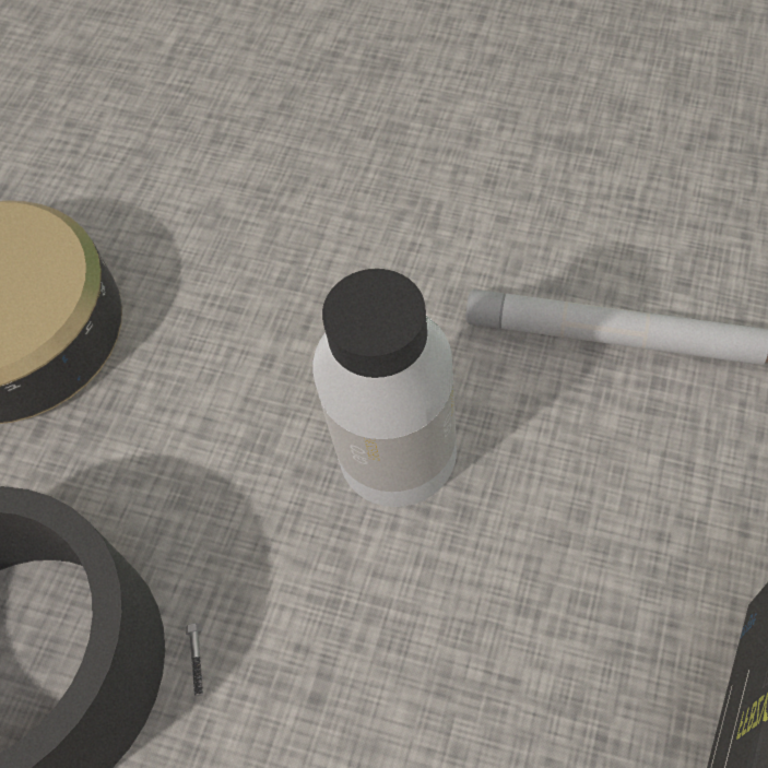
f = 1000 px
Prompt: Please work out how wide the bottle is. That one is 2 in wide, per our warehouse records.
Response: 2 in

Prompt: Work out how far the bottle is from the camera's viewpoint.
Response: 14.4 in

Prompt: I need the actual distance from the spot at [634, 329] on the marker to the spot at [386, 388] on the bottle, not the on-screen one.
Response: 6.2 in

